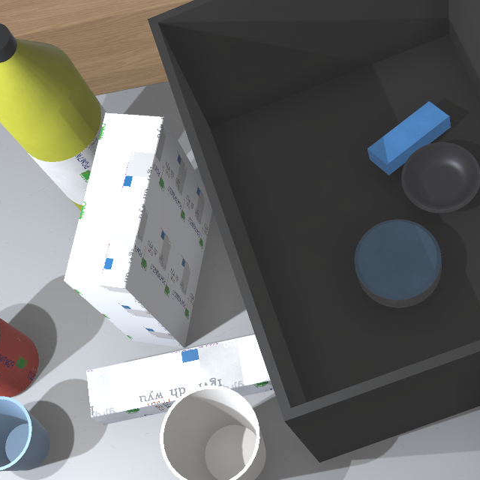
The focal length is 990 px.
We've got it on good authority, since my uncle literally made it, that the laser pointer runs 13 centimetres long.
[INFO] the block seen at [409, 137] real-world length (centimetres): 9
